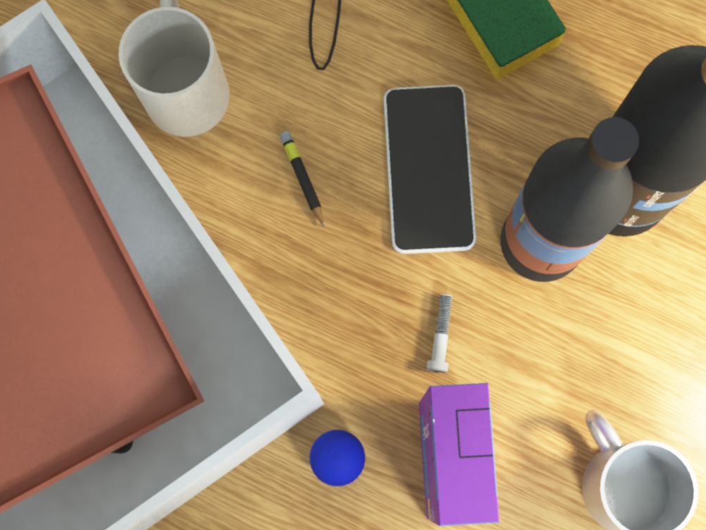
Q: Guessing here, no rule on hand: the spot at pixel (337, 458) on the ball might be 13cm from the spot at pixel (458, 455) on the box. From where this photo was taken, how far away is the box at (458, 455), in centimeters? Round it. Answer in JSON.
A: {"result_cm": 79}
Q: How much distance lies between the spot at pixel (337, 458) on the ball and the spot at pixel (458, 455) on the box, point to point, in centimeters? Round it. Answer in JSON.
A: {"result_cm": 16}
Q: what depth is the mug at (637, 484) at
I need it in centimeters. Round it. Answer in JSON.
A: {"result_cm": 95}
